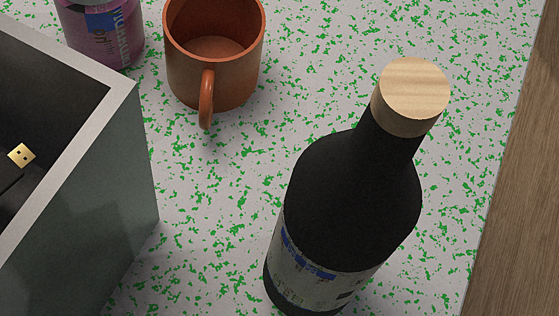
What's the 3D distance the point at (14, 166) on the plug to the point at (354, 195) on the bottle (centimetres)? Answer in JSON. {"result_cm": 20.7}
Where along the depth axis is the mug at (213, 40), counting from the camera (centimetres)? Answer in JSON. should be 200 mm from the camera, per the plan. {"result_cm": 63.1}
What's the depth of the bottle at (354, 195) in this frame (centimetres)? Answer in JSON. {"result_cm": 34}
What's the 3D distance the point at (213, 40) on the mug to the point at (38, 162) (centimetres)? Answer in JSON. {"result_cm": 19.3}
